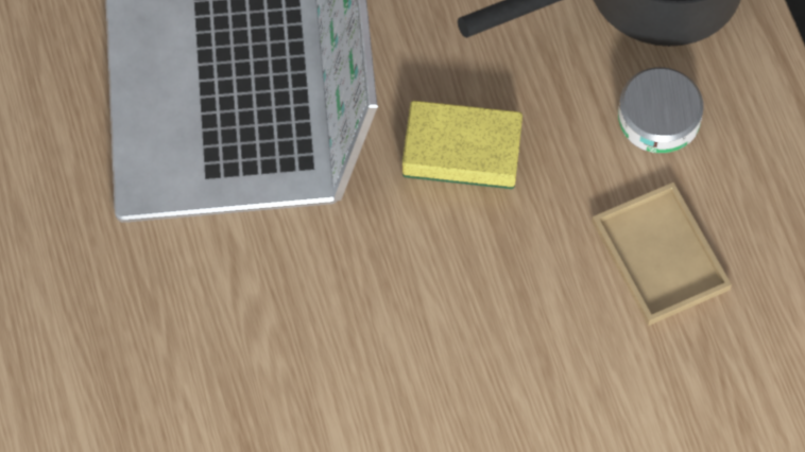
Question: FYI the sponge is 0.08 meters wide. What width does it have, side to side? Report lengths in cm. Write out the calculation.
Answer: Actual size ≈ 8.0 cm (from the question)
There's nothing to calculate: the width is 8.0 cm.
